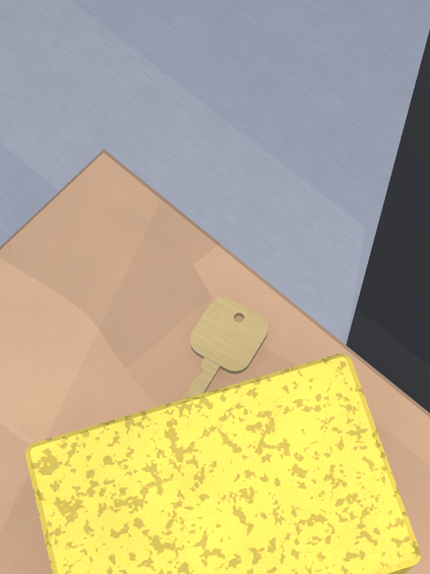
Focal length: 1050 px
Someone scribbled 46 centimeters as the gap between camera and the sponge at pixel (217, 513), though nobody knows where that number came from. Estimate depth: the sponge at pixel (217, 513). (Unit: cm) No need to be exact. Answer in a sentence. Along the camera's viewing axis, the sponge at pixel (217, 513) is 34 centimeters out.
